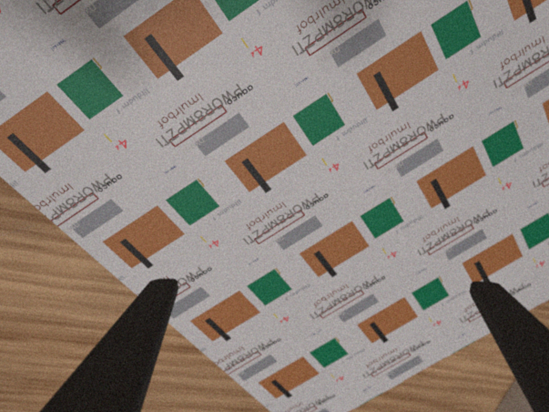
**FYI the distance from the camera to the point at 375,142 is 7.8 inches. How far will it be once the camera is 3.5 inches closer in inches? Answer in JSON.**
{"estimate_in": 4.3}

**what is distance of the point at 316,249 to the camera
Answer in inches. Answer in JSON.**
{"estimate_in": 8.6}

